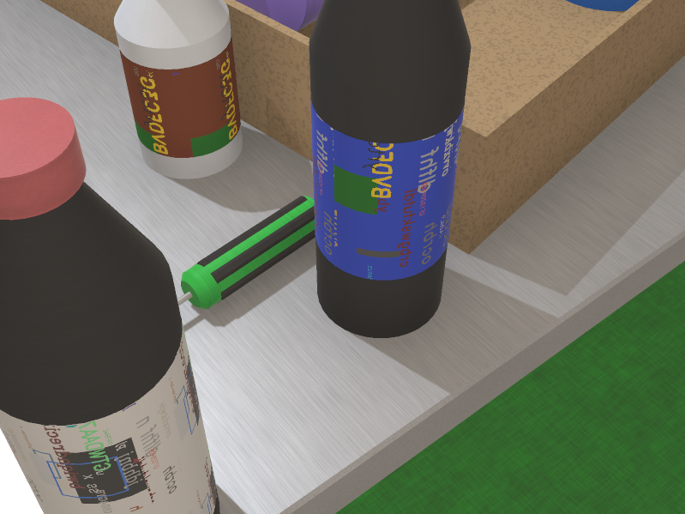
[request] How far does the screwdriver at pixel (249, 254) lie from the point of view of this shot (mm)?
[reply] 420 mm
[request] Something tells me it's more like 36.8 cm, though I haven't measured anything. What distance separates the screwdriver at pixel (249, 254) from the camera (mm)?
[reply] 420 mm
